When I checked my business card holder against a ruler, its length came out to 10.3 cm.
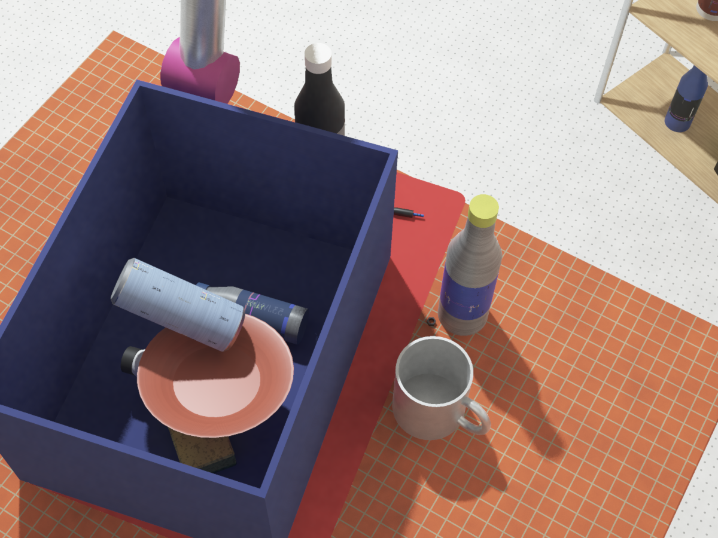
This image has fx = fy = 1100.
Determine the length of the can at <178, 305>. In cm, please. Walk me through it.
Distance from the camera ≈ 114.1 cm
Edges: (118, 279), (239, 332)
Size in pixels = √((239 − 118)² + (332 − 279)²) = 132 px
Actual size = distance from the camera × size in pixels ÷ focal length = 114.1 × 132 ÷ 1100 = 13.7 cm
